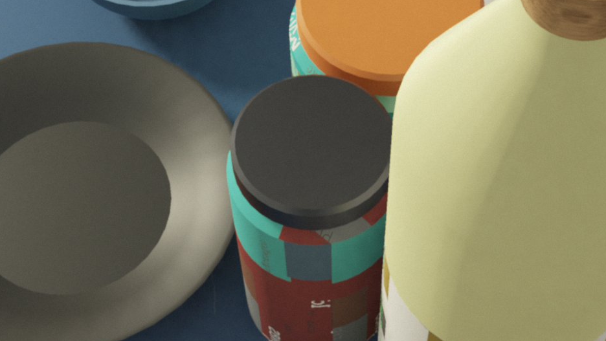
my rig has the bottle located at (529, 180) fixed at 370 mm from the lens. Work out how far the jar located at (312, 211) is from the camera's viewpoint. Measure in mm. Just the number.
515

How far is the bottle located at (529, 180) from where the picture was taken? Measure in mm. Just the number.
370

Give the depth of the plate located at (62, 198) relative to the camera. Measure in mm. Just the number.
708

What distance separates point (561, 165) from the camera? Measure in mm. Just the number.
365

